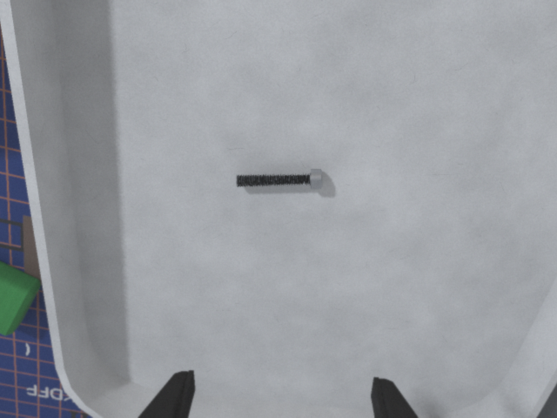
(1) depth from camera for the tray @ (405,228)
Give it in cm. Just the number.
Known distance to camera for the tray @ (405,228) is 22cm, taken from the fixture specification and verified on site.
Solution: 22
